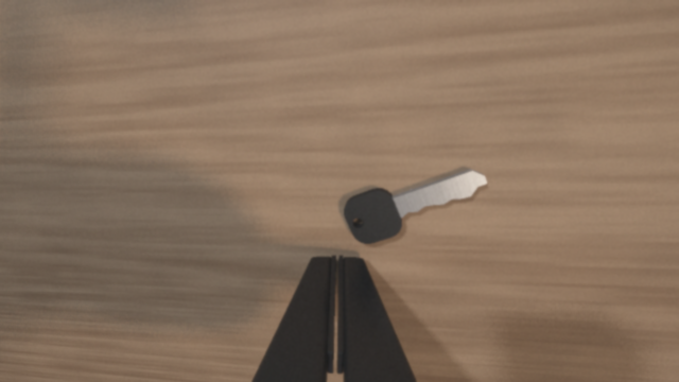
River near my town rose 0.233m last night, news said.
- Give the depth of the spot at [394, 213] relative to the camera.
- roughly 0.109m
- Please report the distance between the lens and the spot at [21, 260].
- roughly 0.147m
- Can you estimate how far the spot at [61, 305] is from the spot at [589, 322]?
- roughly 0.234m
